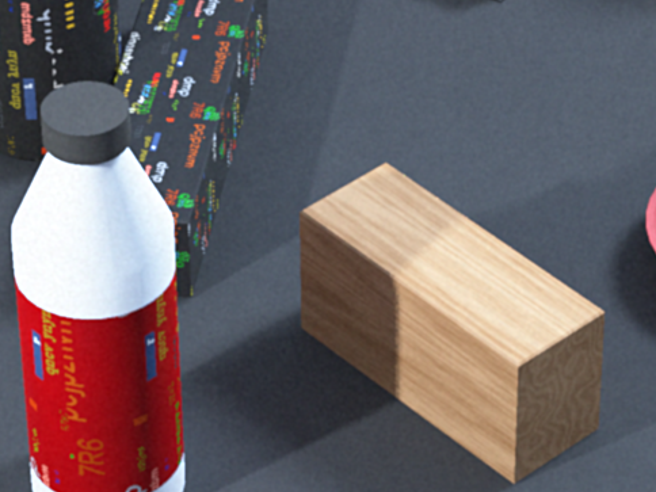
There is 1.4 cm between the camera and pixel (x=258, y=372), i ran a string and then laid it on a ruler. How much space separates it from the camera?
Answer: 1.4 cm can't be right. It looks like about 1.38 m.
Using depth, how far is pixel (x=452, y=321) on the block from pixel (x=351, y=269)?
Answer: ~0.06 m
